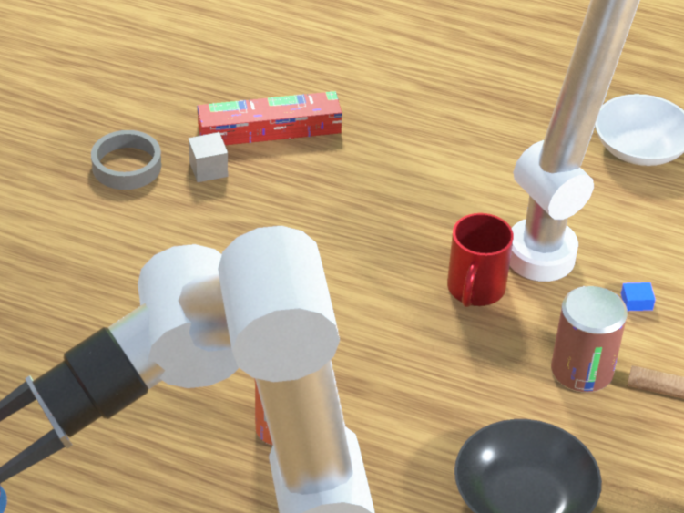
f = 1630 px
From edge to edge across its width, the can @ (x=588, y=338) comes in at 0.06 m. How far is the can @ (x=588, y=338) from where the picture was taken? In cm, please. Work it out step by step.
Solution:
Real size ≈ 6.0 cm (your figure)
Endpoints: (556, 333), (619, 345)
Size in the image = sqrt((619 - 556)^2 + (345 - 333)^2) = 64 px
Distance from the camera = focal length * real size / size in the image = 1630 * 6.0 / 64 = 152.8 cm
